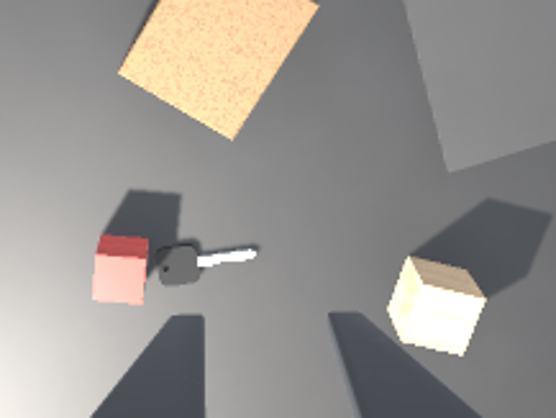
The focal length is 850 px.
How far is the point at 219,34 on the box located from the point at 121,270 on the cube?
Roughly 137mm.
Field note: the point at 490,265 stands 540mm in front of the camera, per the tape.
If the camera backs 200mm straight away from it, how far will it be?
740mm.
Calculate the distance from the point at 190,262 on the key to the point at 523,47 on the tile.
Roughly 231mm.
